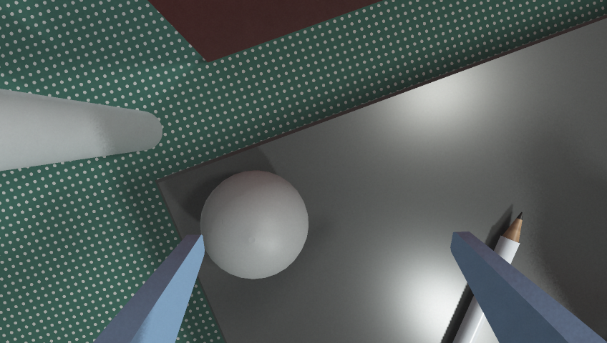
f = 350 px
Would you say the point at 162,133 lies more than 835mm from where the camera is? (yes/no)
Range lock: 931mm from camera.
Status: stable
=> Yes
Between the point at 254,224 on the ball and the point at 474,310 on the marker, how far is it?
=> Straight line: 188mm.
